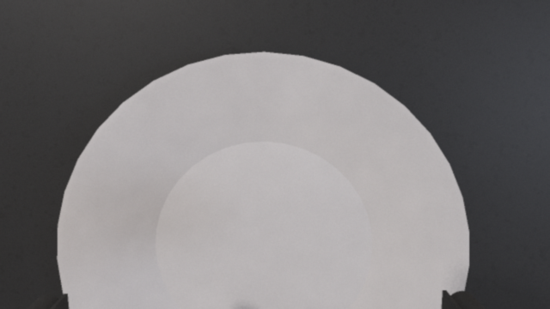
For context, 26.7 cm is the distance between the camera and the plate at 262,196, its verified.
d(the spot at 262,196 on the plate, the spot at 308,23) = 10.1 cm
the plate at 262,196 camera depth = 26.7 cm
